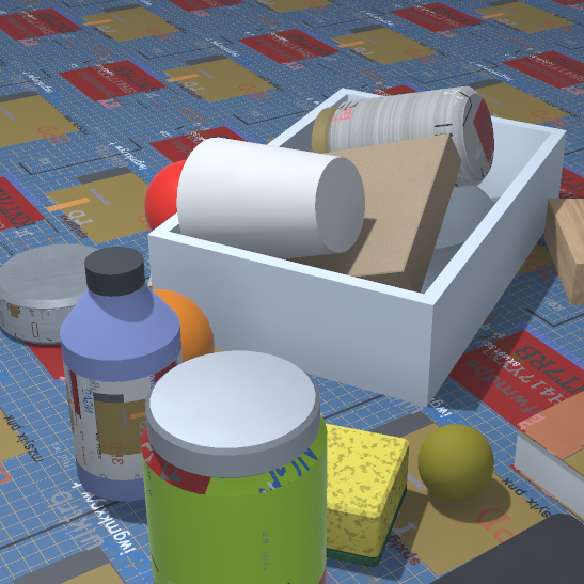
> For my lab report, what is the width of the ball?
42mm
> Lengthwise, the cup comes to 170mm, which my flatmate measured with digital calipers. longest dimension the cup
170mm
